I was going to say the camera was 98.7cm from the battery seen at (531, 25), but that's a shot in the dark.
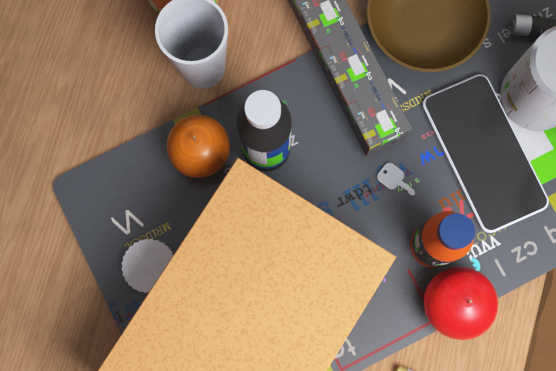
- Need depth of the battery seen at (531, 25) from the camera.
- 83.7cm
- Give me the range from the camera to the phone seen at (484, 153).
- 82.7cm
